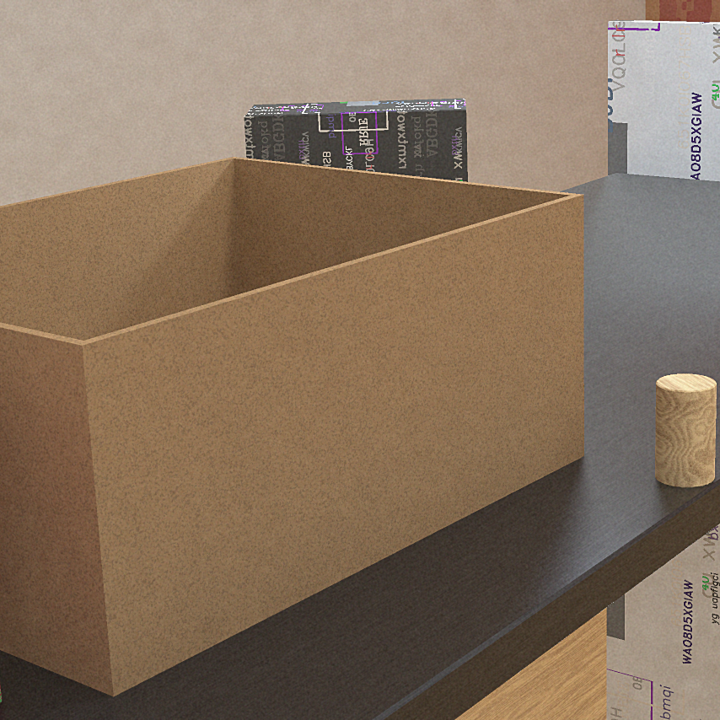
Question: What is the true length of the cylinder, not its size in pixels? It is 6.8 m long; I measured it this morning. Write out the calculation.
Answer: 6.8 m can't be right, so I'll go by the picture.
Depth: about 101.2 cm
Edges: (684, 487), (686, 374)
Size in the image = sqrt((686 - 684)^2 + (487 - 374)^2) = 113 px
Focal length: about 1670 px
Actual size = depth * size in the image / focal length = 101.2 * 113 / 1670 = 6.8 cm
